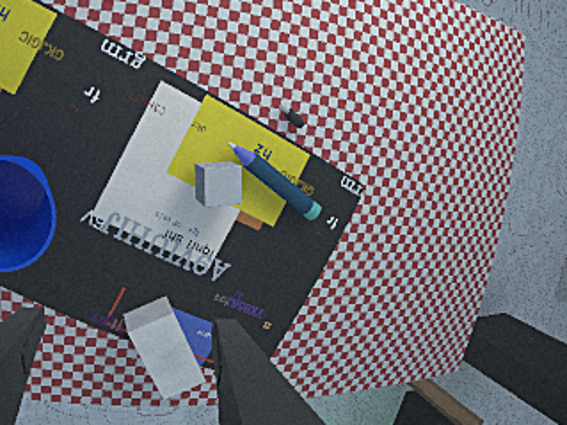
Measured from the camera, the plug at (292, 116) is 45.1 centimetres away.
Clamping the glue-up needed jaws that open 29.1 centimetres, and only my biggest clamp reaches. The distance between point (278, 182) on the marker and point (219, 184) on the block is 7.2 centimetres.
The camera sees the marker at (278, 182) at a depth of 47.7 centimetres.
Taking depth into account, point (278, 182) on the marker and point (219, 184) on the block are 7.2 centimetres apart.
